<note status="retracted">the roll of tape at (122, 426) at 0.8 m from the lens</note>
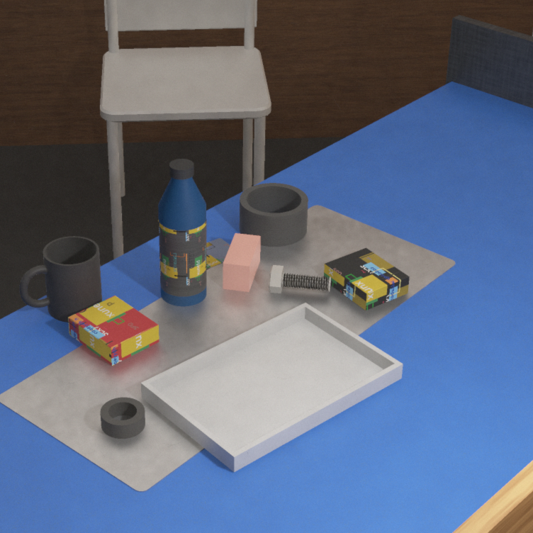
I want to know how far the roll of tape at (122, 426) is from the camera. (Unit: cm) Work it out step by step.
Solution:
Real size ≈ 4.9 cm
Edge pixels: (101, 417), (144, 417)
Size in pixels = 144 − 101 = 43 px
Focal length ≈ 1250 px
Distance from the camera = focal length × real size ÷ size in pixels = 1250 × 4.9 ÷ 43 = 142.4 cm
